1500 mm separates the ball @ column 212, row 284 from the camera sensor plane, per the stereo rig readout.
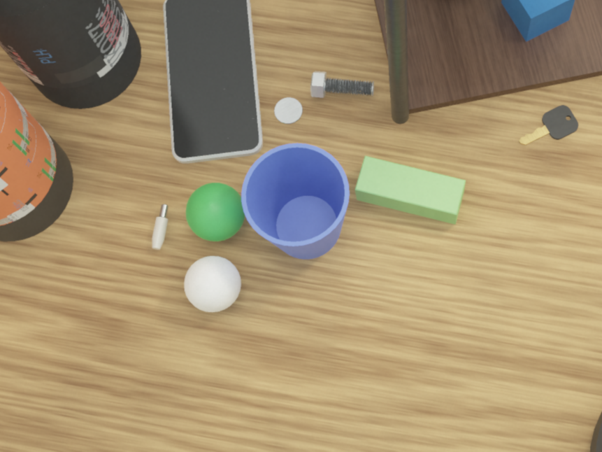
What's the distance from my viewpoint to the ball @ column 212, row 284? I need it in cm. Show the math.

Distance from the camera ≈ 150.0 cm (from the question)
There's nothing to calculate: the depth is 150.0 cm.
